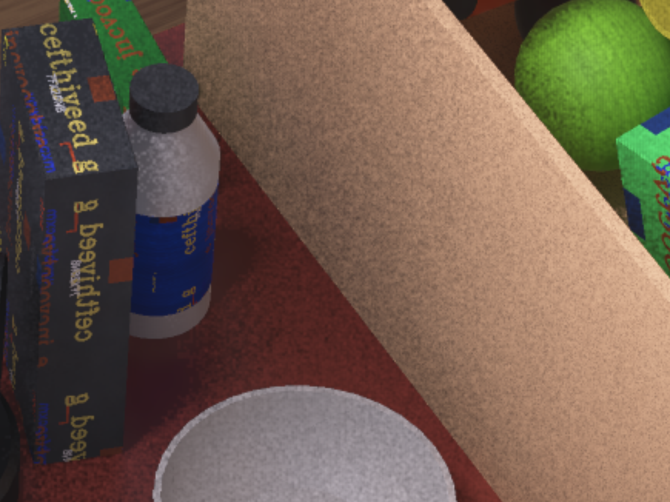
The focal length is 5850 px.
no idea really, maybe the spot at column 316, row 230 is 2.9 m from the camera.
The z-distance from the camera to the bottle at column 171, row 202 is 2.5 m.
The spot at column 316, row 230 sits 2.6 m from the camera.
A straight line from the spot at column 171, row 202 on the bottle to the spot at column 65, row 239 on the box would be 0.1 m long.
